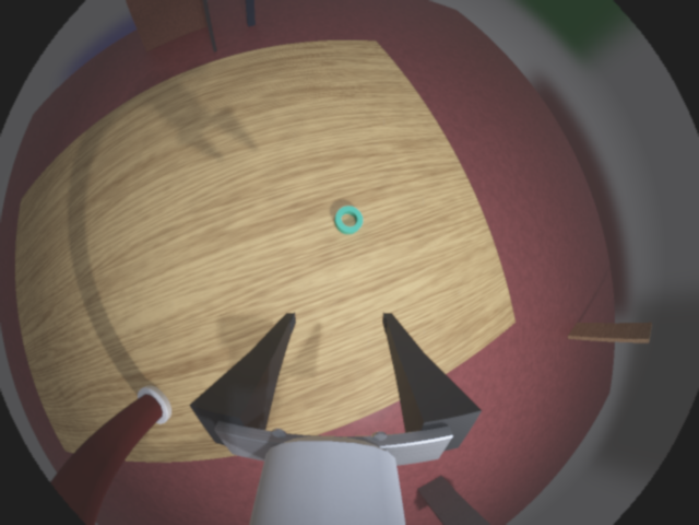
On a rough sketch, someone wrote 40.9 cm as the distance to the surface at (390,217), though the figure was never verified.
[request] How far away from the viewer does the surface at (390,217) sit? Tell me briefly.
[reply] 48.3 cm, roughly.
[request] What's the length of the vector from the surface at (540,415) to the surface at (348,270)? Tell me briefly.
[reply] About 265.7 cm apart.
